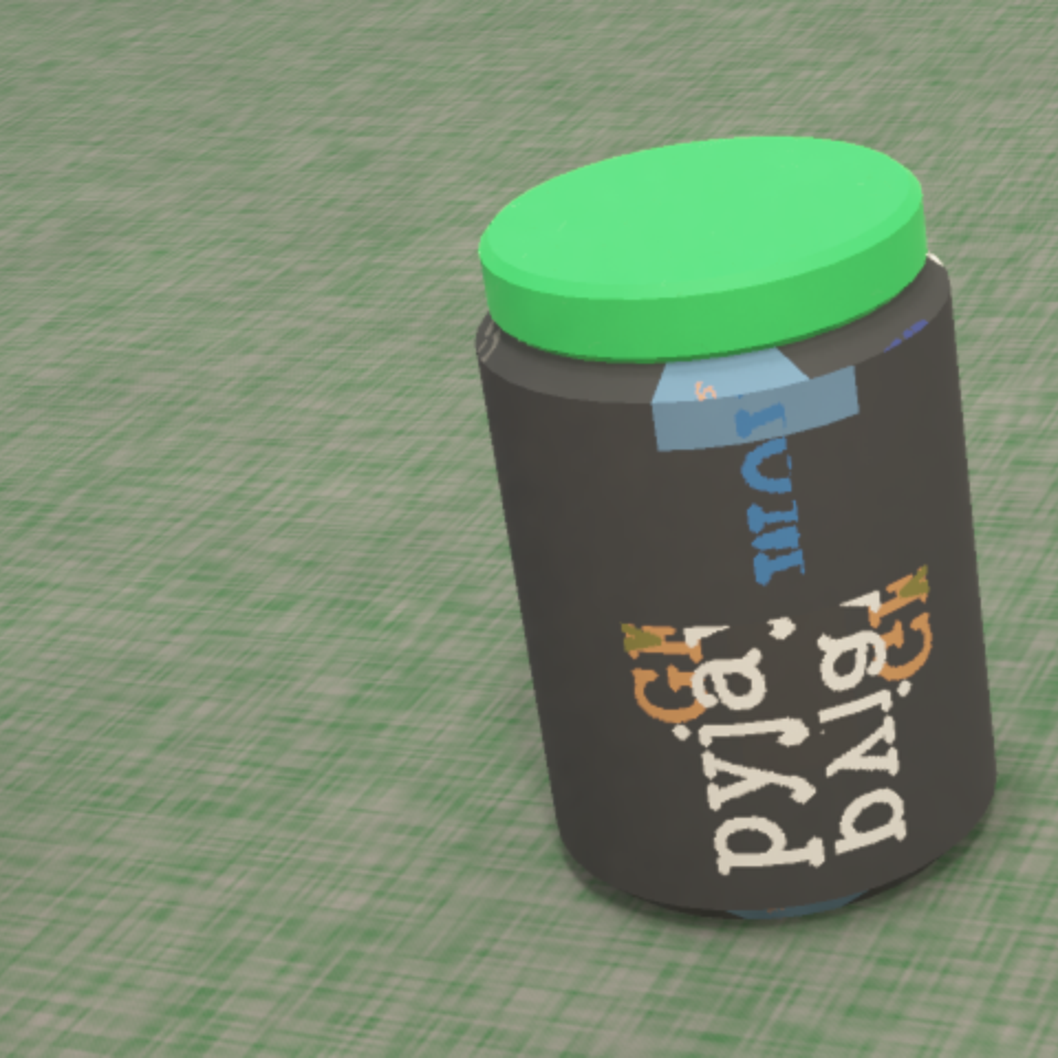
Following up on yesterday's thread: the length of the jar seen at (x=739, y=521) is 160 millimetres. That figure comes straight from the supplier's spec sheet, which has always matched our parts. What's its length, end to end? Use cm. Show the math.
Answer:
True size = 16.0 cm (your figure)
Answer: 16.0 cm
